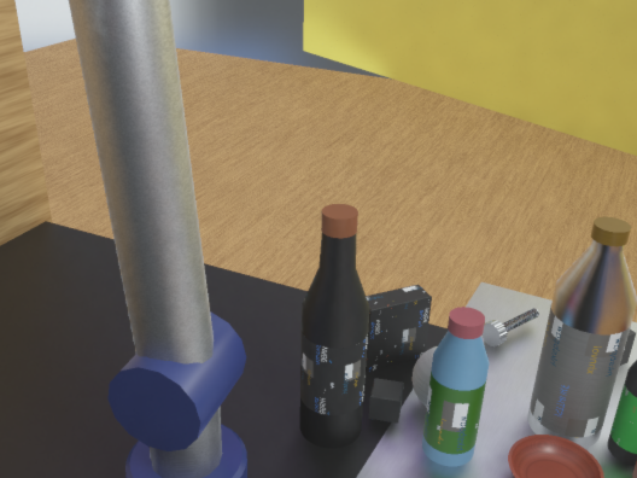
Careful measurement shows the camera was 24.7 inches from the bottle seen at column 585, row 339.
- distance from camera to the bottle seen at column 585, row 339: 24.7 inches
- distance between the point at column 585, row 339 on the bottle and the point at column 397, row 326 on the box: 8 inches
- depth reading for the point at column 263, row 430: 27.4 inches
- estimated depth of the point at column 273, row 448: 26.5 inches
